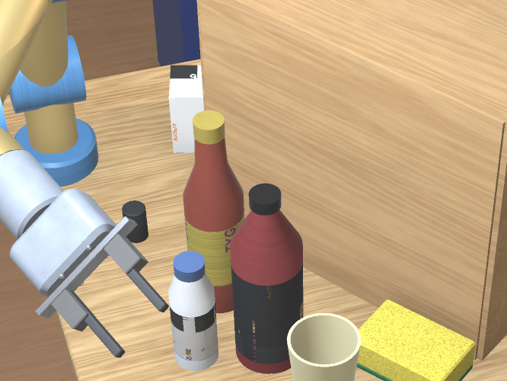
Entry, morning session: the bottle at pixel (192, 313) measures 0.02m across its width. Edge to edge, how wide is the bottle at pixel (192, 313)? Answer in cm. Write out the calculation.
Actual span ≈ 2.0 cm (from the question)
So the width is 2.0 cm.
